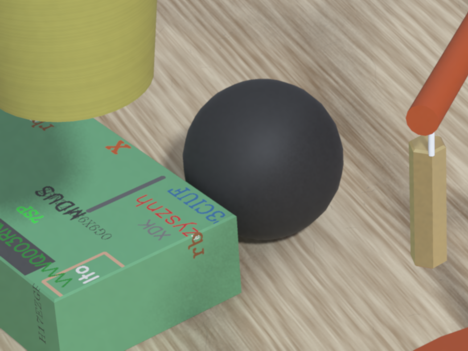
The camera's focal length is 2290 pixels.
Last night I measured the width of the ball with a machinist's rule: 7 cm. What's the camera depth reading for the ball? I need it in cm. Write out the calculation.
True size = 7.0 cm (as stated)
Endpoints: (211, 98), (322, 214)
Apparent size = √((322 - 211)² + (214 - 98)²) = 161 px
Depth = focal length · true size / apparent size = 2290 · 7.0 / 161 = 99.6 cm
